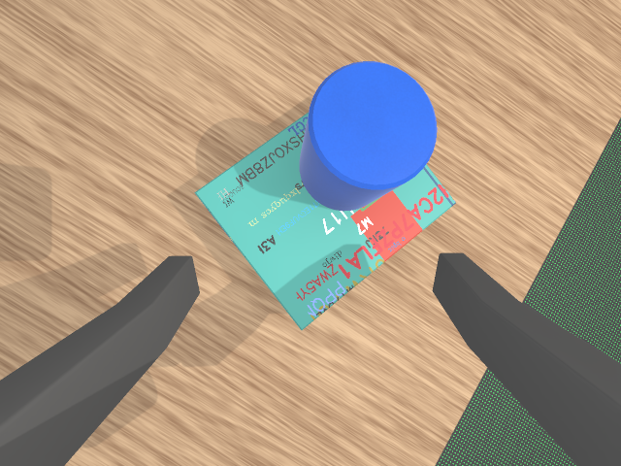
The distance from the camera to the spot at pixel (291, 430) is 179 millimetres.
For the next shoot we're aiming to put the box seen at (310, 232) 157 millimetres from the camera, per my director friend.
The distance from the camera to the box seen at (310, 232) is 149 millimetres.
